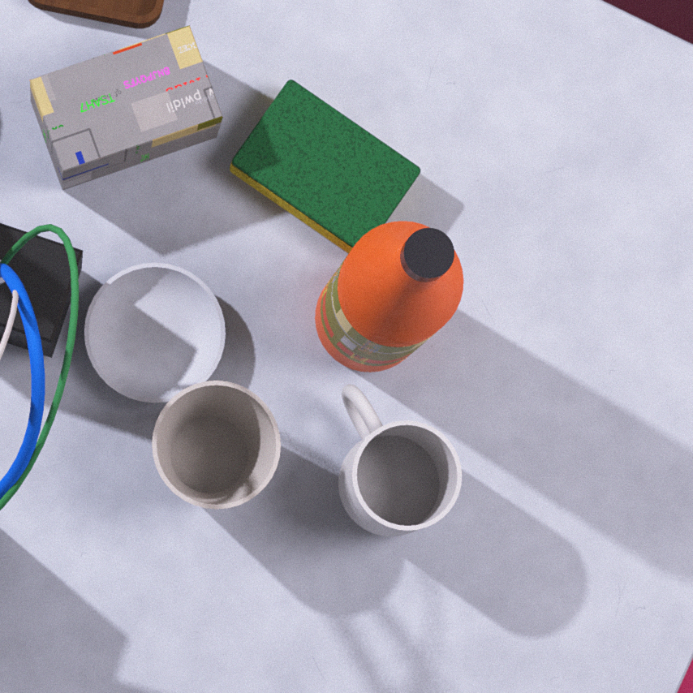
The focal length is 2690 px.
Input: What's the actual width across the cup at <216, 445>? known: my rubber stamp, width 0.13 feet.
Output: 0.3 feet.
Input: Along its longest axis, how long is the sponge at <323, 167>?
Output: 0.4 feet.
